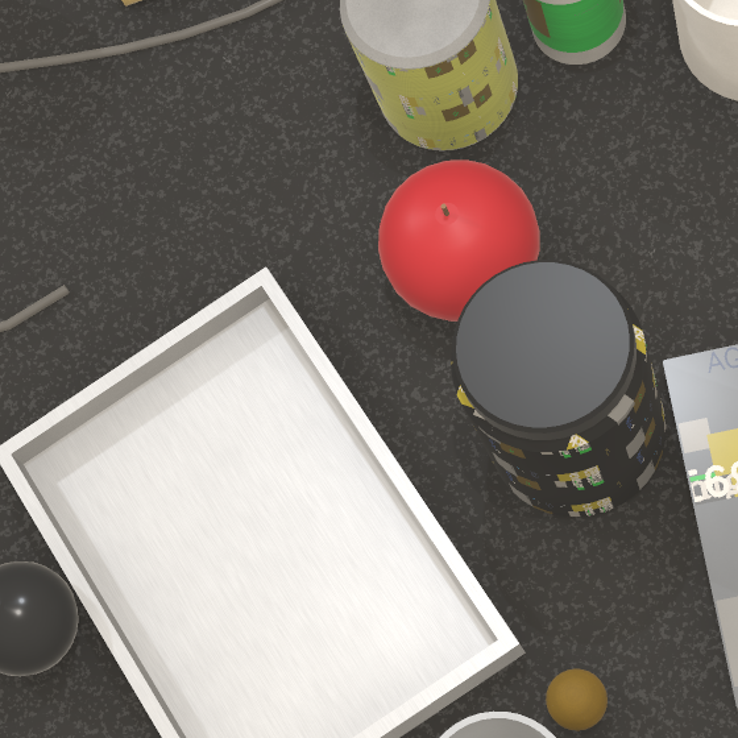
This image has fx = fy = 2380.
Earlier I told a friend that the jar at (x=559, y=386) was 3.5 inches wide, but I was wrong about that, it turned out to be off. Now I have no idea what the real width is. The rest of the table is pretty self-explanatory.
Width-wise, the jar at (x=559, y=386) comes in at 3.3 inches.
